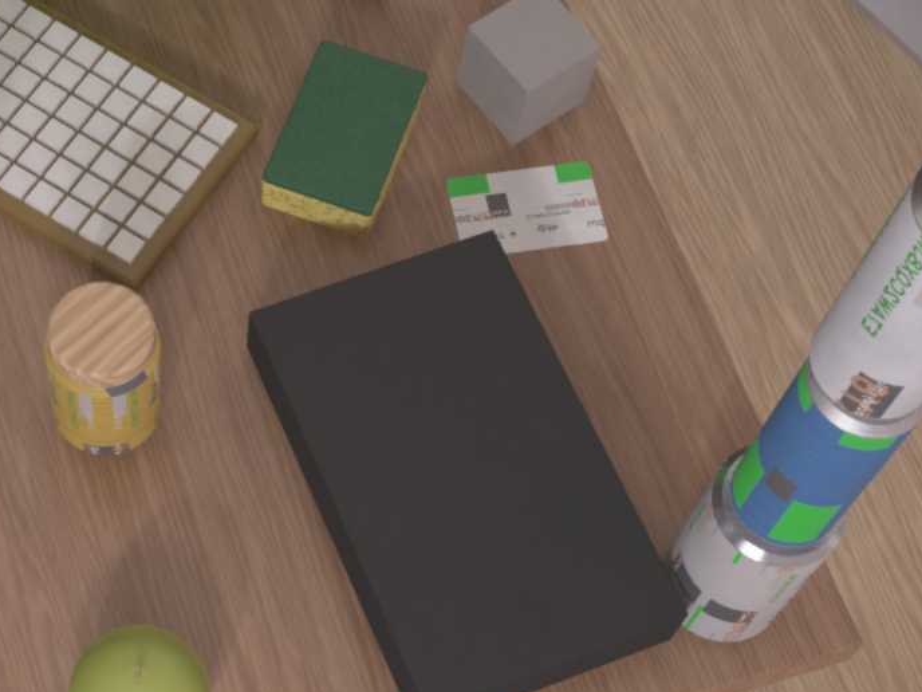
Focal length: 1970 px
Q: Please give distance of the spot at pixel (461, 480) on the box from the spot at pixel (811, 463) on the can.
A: 8.7 inches.
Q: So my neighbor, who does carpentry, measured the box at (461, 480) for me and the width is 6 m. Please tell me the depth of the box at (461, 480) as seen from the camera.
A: 40.9 inches.
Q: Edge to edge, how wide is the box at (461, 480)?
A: That 6 m doesn't fit this picture. I'd estimate 6 inches.
